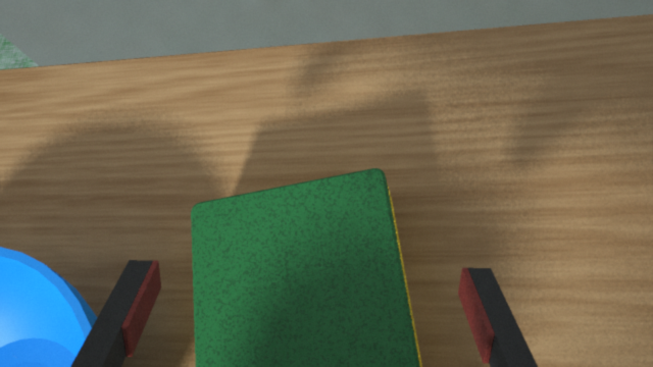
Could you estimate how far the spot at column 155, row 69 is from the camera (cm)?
About 26.6 cm.
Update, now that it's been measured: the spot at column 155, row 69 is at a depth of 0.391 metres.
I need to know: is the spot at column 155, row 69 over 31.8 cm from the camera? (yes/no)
yes
